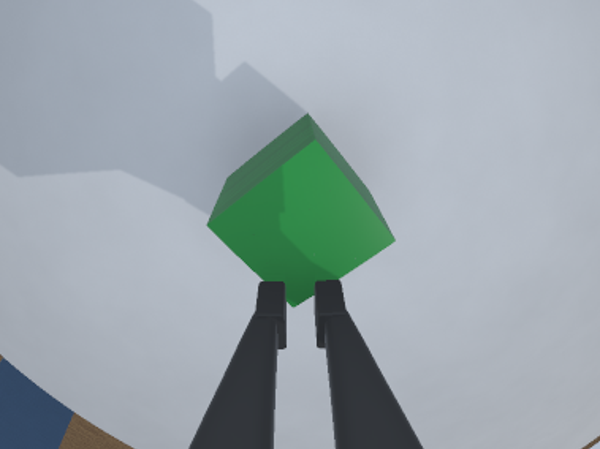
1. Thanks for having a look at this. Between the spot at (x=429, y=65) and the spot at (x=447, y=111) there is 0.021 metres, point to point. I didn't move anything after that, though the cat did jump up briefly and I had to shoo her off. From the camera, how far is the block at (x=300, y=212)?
0.108 metres
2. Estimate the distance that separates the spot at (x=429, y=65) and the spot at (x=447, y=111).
0.021 metres
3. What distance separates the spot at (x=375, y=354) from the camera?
0.201 metres
